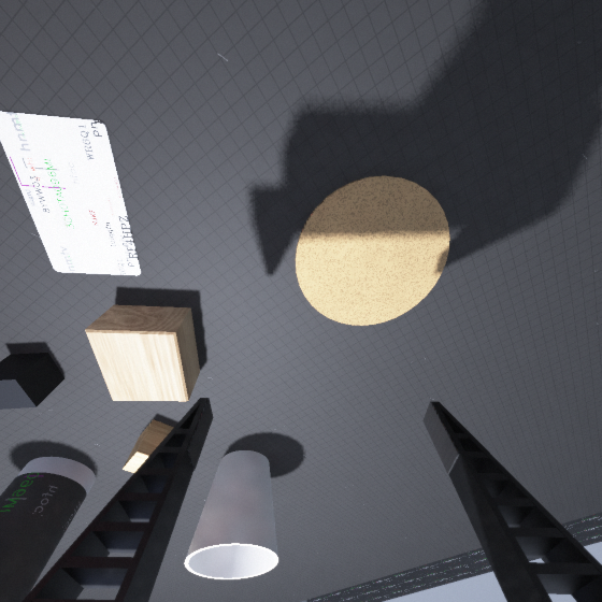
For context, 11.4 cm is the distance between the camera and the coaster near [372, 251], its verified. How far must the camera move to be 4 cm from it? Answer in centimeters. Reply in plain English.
That would be 7.4 cm.
